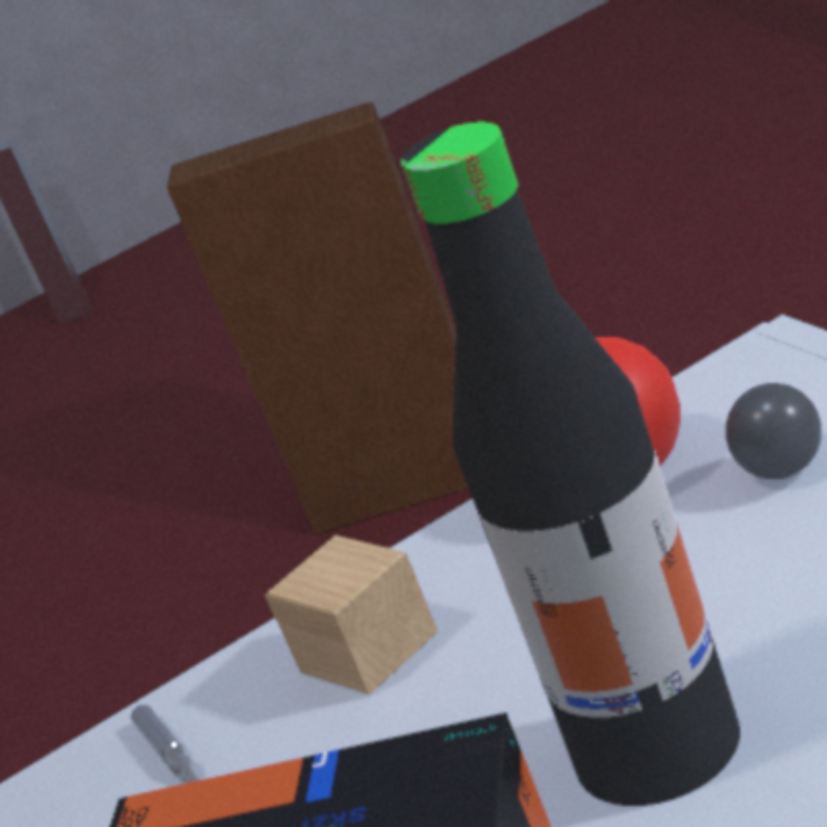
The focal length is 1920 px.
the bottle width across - 5.8cm
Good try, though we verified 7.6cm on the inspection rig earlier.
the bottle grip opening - 7.6cm
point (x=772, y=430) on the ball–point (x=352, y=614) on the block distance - 23.8cm
